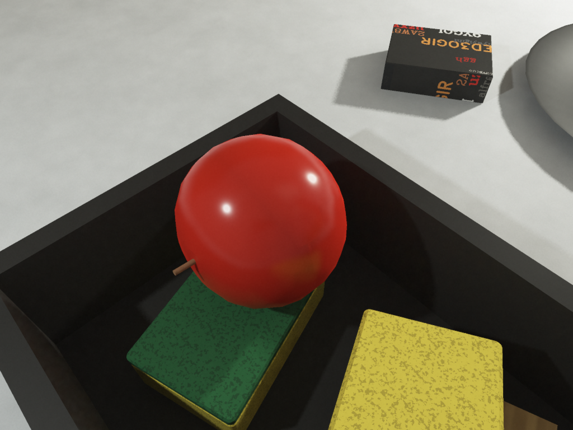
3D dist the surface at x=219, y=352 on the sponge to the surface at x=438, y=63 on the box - 31 cm
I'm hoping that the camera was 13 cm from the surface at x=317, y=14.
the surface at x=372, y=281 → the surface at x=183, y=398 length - 13.2 cm
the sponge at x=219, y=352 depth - 21.9 cm
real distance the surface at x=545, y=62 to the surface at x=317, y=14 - 23.8 cm
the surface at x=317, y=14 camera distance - 50.4 cm
